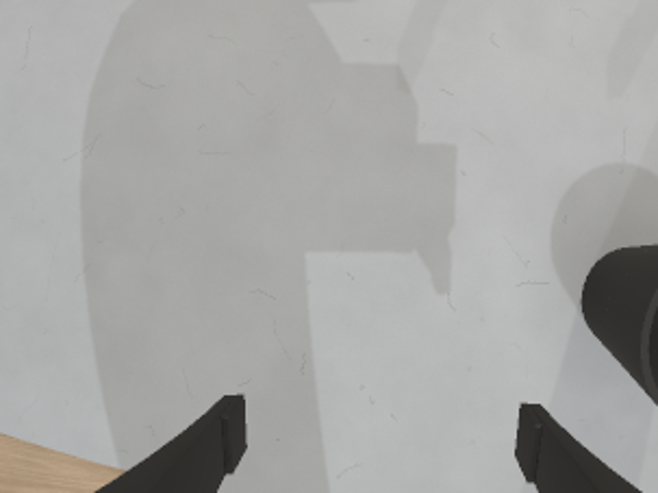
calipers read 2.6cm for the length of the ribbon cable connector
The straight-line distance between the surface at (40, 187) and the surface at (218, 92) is 10cm.
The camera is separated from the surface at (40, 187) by 26cm.
